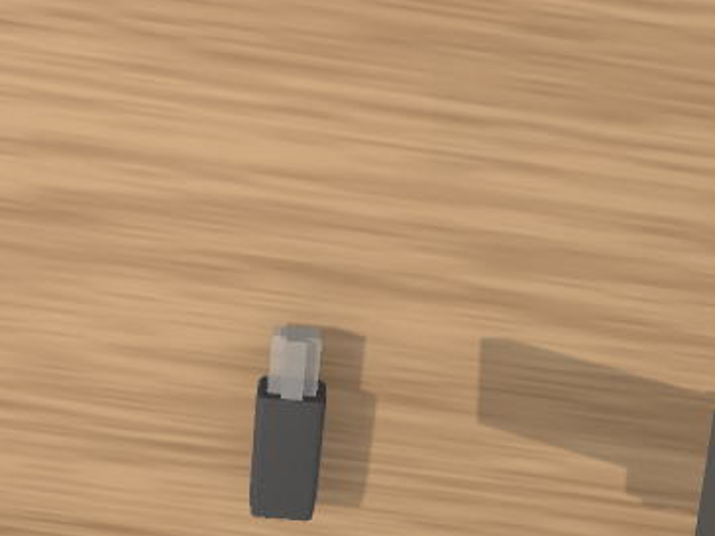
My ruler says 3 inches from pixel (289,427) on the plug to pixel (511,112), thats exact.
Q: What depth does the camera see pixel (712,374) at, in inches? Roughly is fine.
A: approx. 7 inches
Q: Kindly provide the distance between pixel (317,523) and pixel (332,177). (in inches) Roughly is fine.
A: approx. 3 inches
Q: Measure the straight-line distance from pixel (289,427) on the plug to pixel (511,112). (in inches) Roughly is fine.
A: 3 inches
